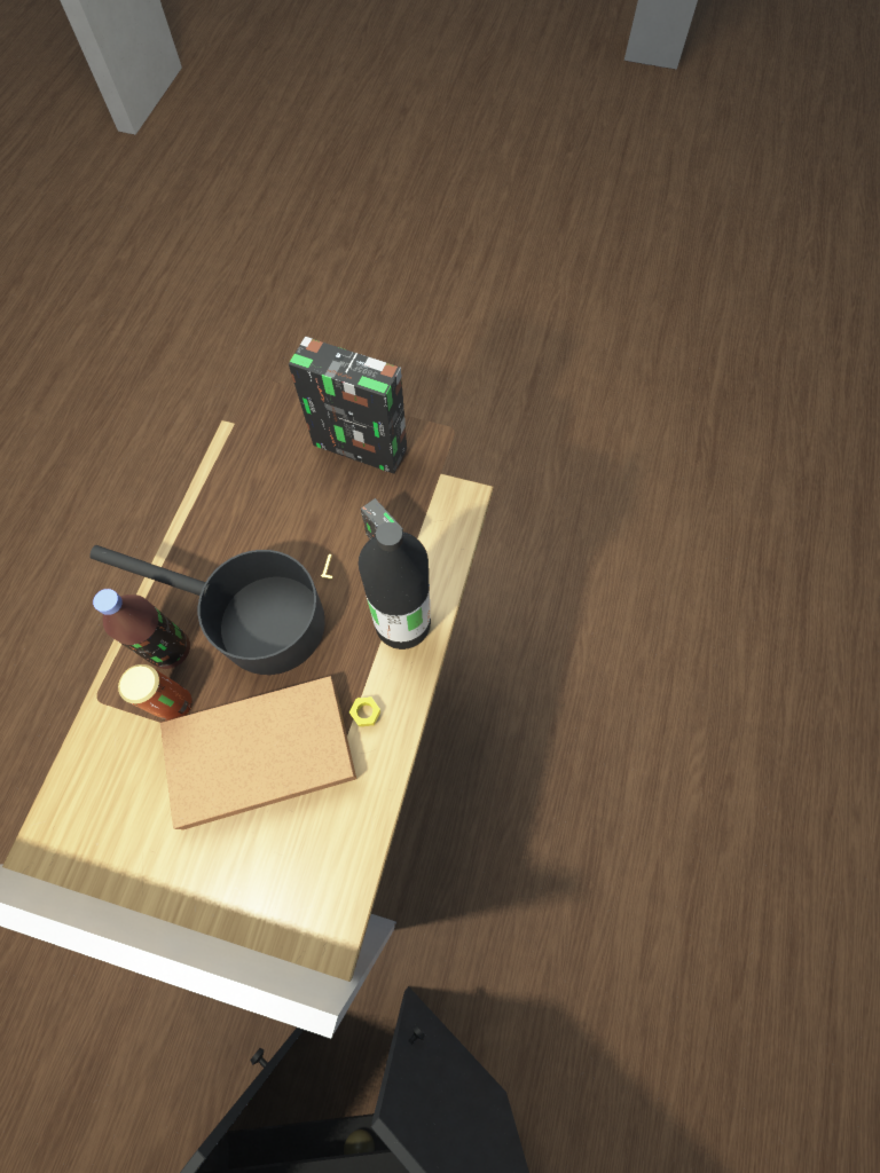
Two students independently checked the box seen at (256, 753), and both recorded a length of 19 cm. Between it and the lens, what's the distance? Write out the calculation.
Physical span = 19.0 cm (your figure)
Edge pixels: (167, 777), (344, 728)
Apparent span = √((344 - 167)² + (777 - 728)²) = 184 px
Focal length ≈ 650 px
Depth = focal length · physical span / apparent span = 650 · 19.0 / 184 = 67.1 cm
